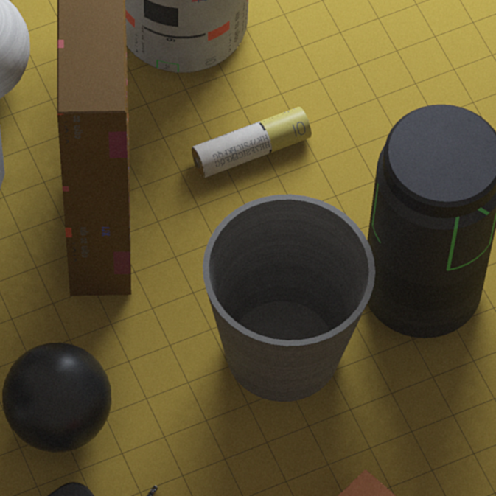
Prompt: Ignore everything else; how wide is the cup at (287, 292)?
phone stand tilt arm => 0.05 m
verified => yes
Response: About 0.08 m.

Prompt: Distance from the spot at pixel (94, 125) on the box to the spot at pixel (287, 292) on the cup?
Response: About 0.19 m.

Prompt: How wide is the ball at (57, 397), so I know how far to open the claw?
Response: About 0.06 m.

